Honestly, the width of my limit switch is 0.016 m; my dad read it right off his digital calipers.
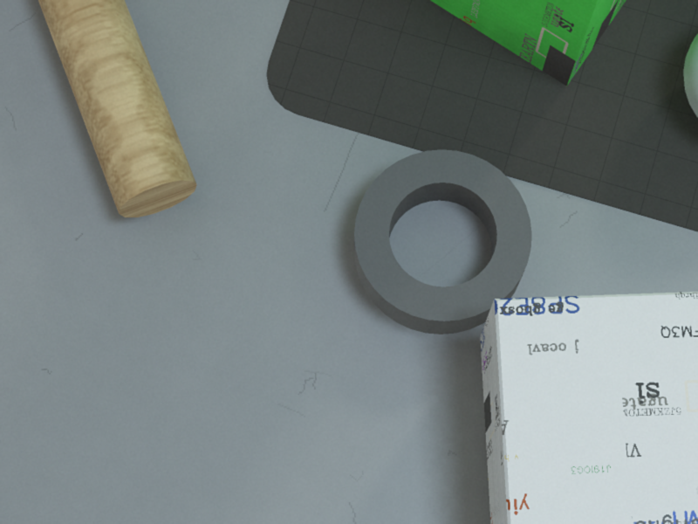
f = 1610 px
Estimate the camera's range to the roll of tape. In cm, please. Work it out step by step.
Physical size ~ 5.2 cm
Edge pixels: (354, 241), (530, 241)
Size in pixels = 530 - 354 = 176 px
Depth = focal length * physical size / size in pixels = 1610 * 5.2 / 176 = 47.6 cm
